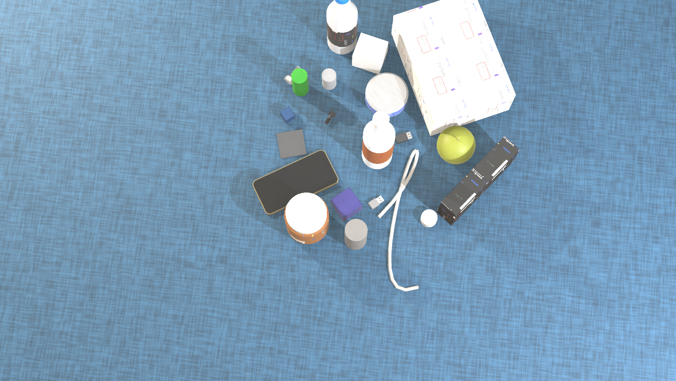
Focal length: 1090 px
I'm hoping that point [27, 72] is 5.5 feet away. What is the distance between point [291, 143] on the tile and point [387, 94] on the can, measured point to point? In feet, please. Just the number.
0.7
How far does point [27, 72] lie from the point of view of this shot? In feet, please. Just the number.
7.2
